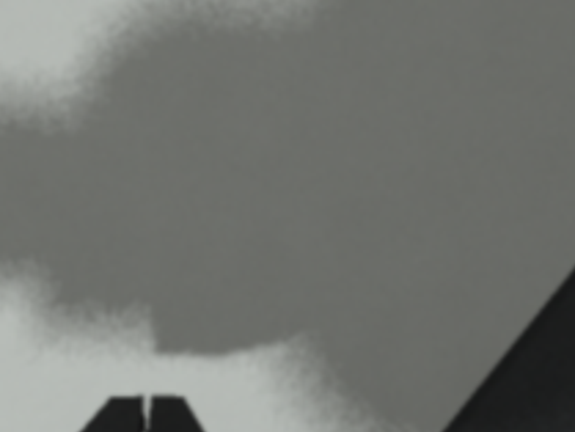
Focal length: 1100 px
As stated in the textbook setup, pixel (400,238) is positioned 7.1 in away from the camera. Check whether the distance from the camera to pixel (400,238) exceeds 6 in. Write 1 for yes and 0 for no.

1

